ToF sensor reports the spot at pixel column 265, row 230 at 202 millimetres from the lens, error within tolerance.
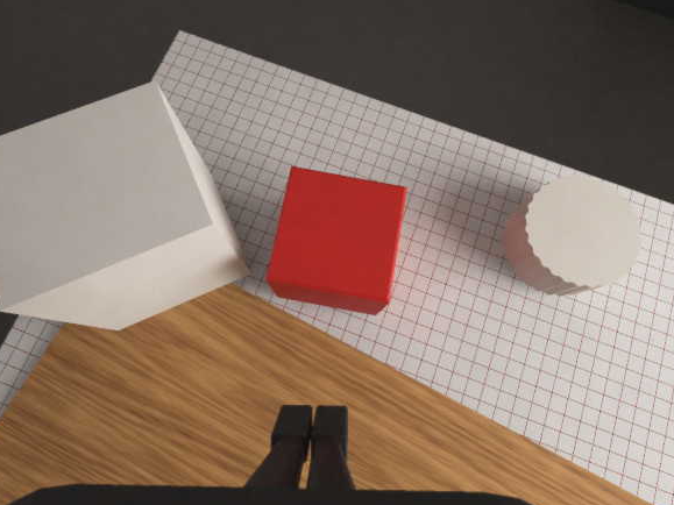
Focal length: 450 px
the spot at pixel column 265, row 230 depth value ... 202 millimetres
